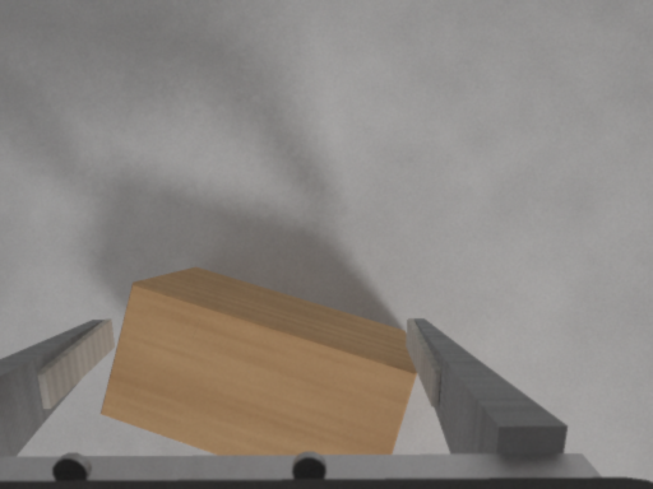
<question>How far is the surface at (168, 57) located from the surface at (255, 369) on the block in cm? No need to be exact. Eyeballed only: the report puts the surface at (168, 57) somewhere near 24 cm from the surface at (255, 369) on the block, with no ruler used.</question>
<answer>Somewhere around 14 cm.</answer>
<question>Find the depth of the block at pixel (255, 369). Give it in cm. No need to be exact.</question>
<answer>Roughly 13 cm.</answer>
